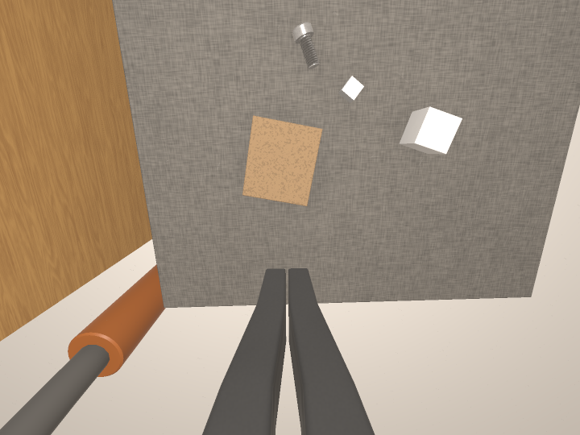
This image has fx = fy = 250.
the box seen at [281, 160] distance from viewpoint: 0.34 meters
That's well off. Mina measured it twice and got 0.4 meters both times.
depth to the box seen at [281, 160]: 0.4 meters
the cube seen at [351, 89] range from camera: 0.38 meters
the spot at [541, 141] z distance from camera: 0.43 meters
